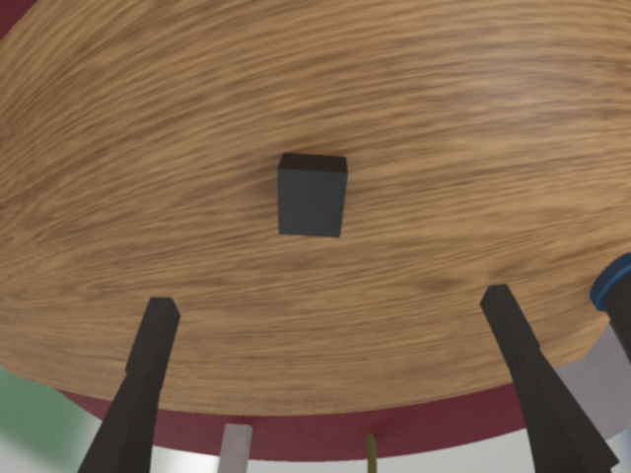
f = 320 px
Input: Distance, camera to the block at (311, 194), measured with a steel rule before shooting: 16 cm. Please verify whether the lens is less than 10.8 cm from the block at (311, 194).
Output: no
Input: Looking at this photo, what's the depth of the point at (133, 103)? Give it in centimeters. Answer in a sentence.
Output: The point at (133, 103) is at a depth of 14.8 cm.
